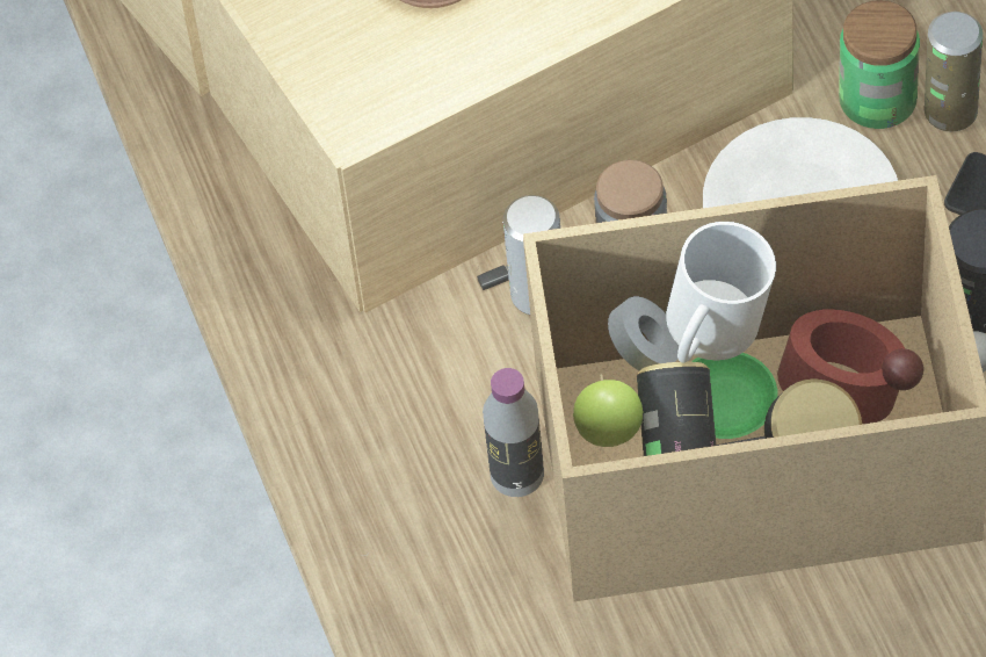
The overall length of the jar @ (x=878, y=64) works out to 13 centimeters.
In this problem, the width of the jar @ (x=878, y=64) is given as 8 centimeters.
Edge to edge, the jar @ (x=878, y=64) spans 8 centimeters.
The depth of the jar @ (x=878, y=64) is 412 centimeters.
